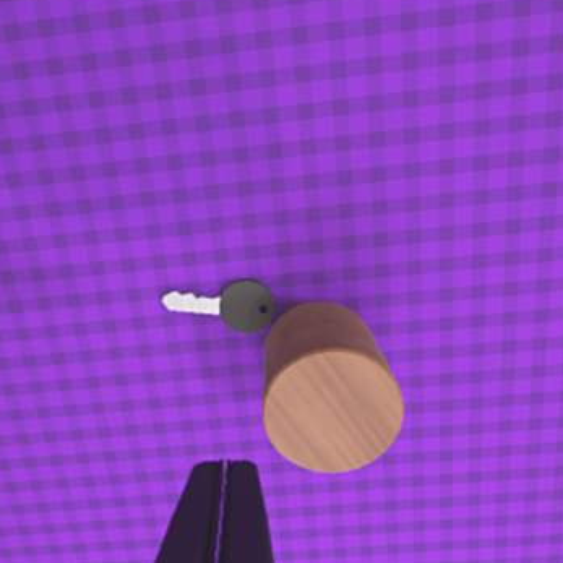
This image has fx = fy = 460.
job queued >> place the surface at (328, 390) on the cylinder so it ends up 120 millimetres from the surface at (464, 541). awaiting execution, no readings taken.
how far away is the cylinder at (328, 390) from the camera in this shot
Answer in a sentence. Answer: Measured from the camera, the cylinder at (328, 390) is 164 millimetres away.
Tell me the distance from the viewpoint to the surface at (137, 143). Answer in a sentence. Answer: The surface at (137, 143) sits 187 millimetres from the camera.
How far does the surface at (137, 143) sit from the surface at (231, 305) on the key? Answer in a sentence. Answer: The surface at (231, 305) on the key and the surface at (137, 143) are 80 millimetres apart.
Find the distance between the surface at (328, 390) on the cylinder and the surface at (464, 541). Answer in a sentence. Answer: In the real scene, the surface at (328, 390) on the cylinder and the surface at (464, 541) are separated by 151 millimetres, point to point.
